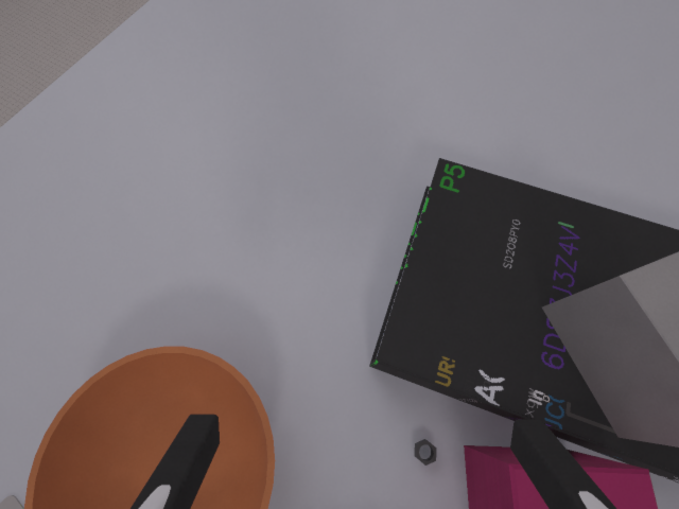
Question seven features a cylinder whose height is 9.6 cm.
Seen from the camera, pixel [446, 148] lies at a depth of 24.2 cm.
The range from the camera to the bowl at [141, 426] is 17.5 cm.
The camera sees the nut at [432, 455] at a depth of 17.3 cm.
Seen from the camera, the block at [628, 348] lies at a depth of 13.1 cm.
